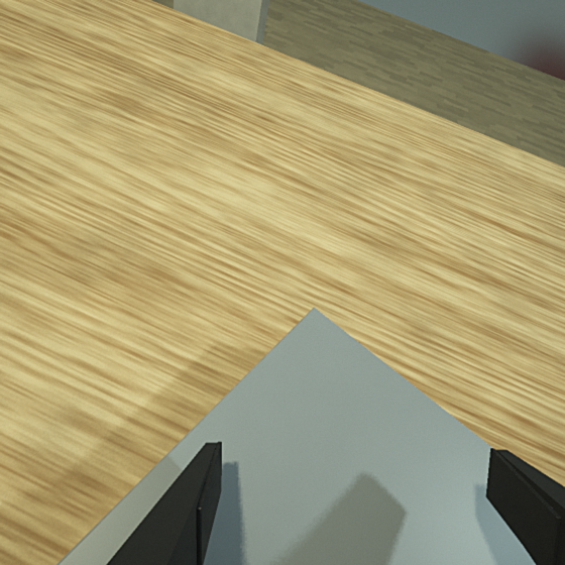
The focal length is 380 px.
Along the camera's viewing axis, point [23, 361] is 0.193 metres out.
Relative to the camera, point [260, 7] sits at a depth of 1.285 metres.
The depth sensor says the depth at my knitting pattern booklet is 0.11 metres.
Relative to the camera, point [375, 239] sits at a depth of 0.308 metres.
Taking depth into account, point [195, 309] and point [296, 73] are 0.358 metres apart.
